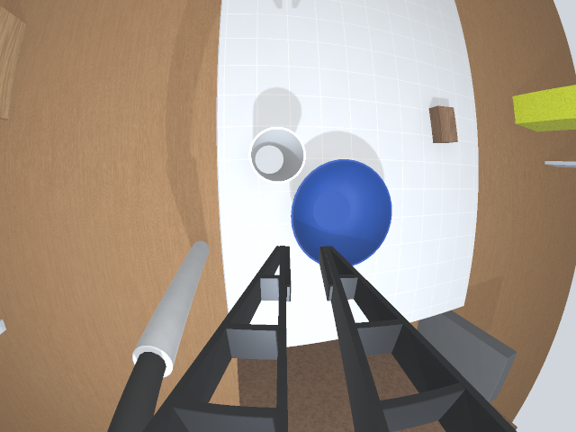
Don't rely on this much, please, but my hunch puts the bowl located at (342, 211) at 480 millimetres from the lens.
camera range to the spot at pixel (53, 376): 1241 millimetres
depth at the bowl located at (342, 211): 492 millimetres
